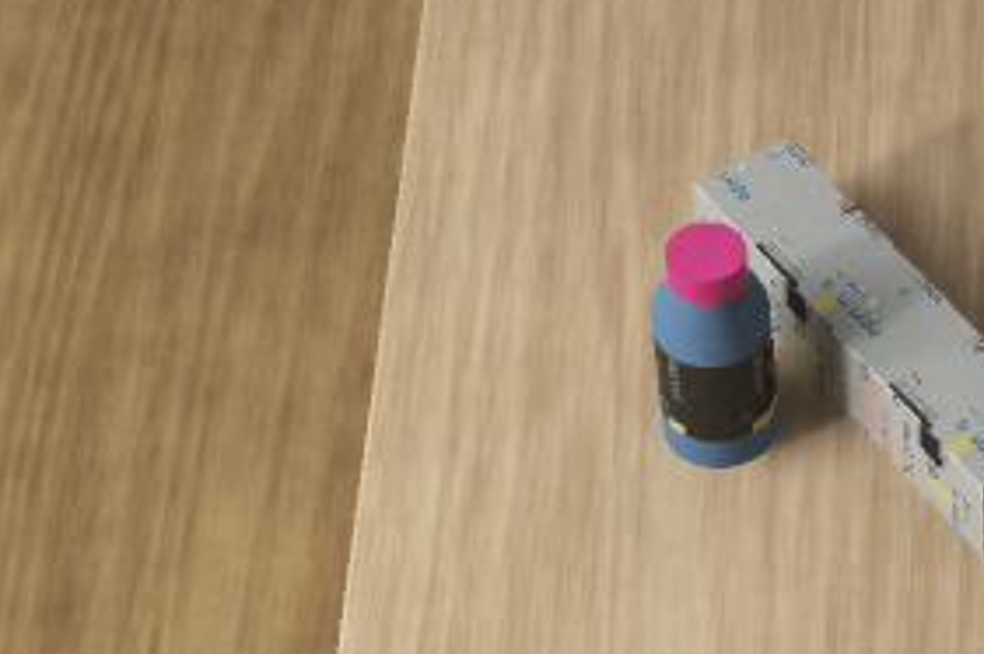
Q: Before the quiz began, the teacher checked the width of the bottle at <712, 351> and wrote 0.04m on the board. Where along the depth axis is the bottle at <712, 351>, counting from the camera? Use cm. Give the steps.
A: True span = 4.0 cm (given)
Edges: (657, 348), (772, 340)
Apparent span = sqrt((772 - 657)^2 + (348 - 340)^2) = 115 px
Focal length ≈ 5160 px
Distance = focal length * true span / apparent span = 5160 * 4.0 / 115 = 179.5 cm
